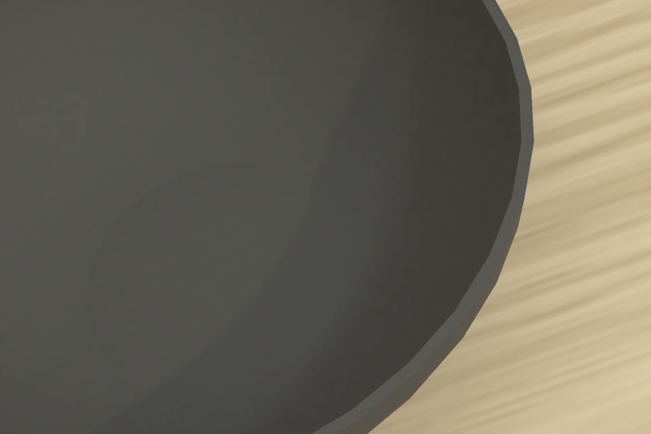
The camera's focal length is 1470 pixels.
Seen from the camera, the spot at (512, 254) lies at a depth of 40 cm.
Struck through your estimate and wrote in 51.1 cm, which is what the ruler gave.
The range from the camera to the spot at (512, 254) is 51.1 cm.
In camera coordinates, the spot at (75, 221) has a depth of 55.6 cm.
